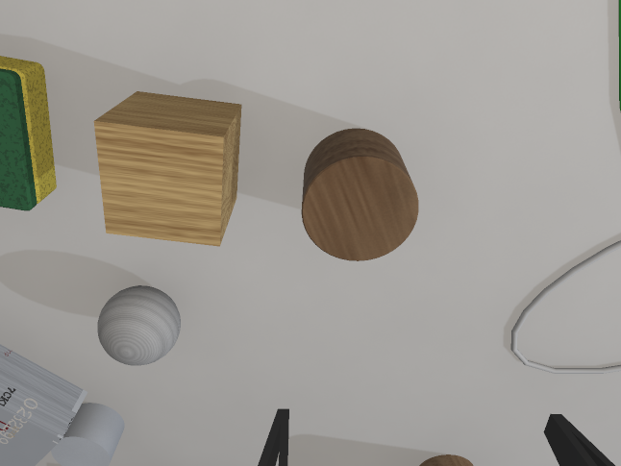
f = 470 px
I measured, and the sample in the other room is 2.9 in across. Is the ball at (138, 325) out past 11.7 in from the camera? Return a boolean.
False
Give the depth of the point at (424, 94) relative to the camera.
7.7 in.
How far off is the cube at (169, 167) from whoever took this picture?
6.5 in.
